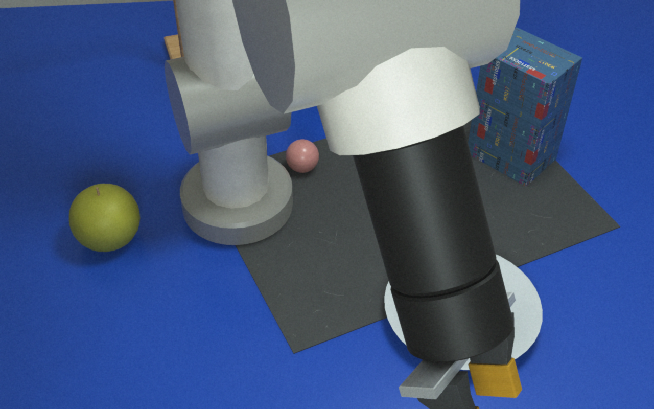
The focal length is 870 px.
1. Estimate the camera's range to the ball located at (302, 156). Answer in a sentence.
The ball located at (302, 156) is at a depth of 101.8 centimeters.
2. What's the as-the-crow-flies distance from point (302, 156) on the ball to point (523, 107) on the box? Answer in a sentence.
The straight-line distance between point (302, 156) on the ball and point (523, 107) on the box is 25.8 centimeters.
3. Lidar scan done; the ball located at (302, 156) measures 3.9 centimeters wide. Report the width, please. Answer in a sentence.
The physical width of the ball located at (302, 156) comes out to 3.9 centimeters.
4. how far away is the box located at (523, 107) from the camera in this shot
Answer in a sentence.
The z-distance from the camera to the box located at (523, 107) is 97.6 centimeters.
